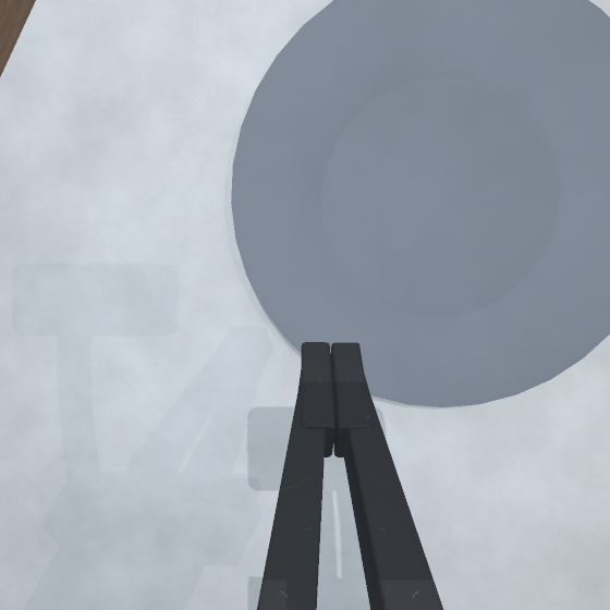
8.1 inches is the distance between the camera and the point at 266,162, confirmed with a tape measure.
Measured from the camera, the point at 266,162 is 8.1 inches away.
